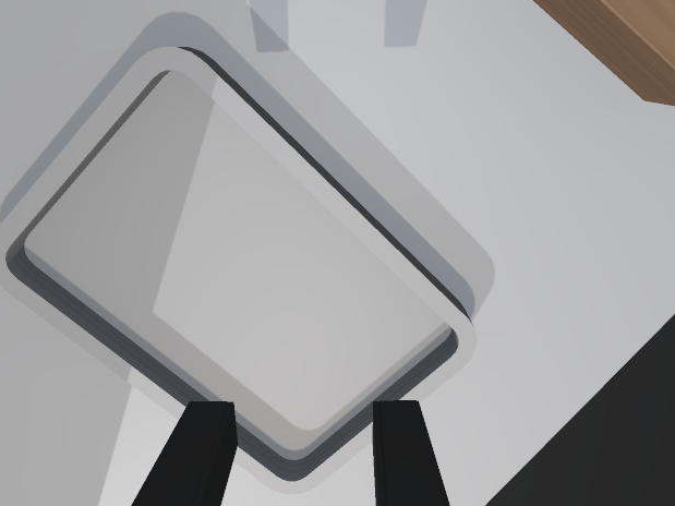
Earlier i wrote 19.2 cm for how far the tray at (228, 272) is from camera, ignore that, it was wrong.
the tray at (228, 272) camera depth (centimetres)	21.6
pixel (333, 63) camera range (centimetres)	19.3
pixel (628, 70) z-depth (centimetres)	18
